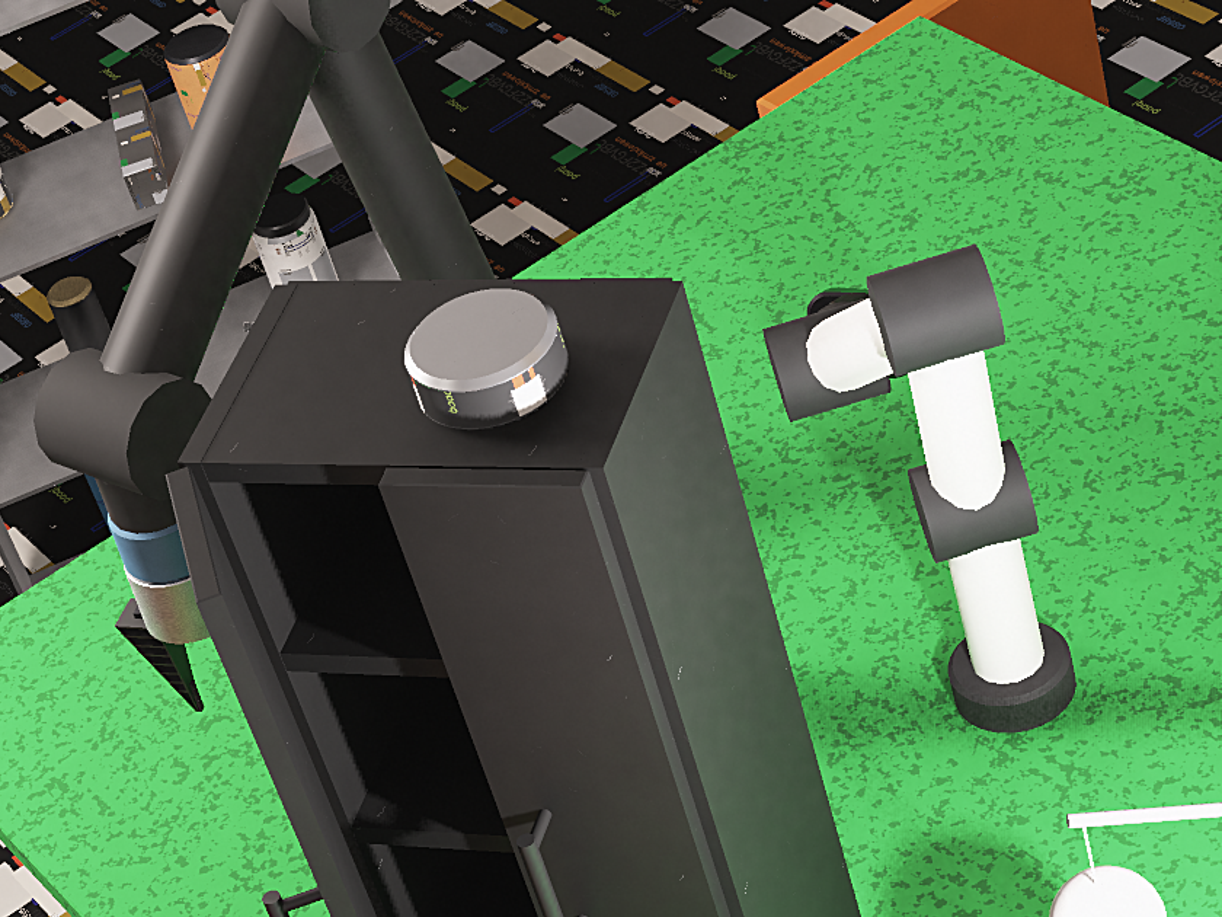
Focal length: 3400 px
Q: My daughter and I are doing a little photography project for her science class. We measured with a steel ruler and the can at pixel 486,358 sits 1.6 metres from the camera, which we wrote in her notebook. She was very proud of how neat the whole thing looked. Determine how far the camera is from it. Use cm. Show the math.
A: Distance = 160.0 cm, as given
So the depth is 160.0 cm.
